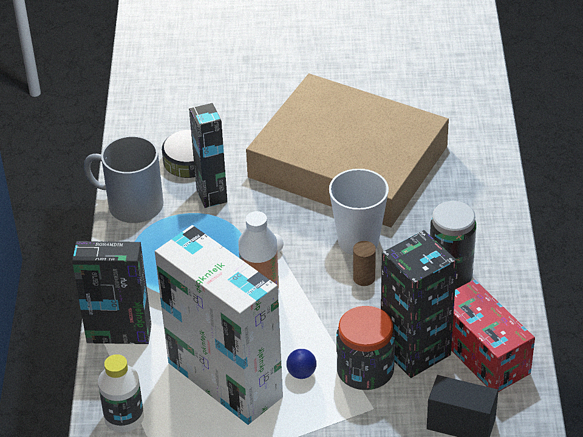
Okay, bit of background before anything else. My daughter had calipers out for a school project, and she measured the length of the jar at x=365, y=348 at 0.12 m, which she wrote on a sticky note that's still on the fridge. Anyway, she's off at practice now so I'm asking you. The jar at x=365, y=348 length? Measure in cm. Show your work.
Actual span = 12.0 cm (from the question)
Answer: 12.0 cm
